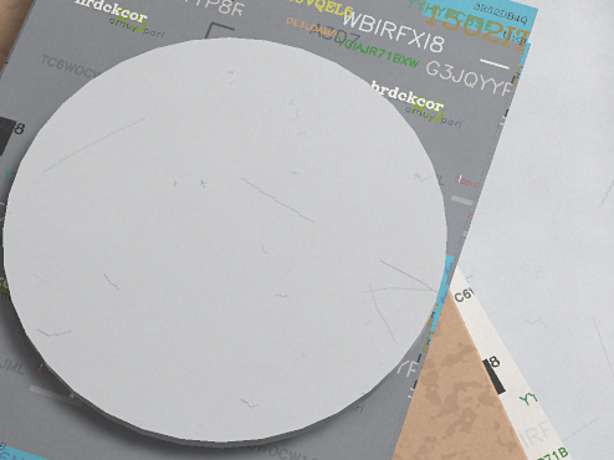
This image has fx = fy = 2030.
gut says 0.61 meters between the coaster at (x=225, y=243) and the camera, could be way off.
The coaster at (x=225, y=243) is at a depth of 0.46 meters.
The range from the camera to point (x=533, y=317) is 0.6 meters.
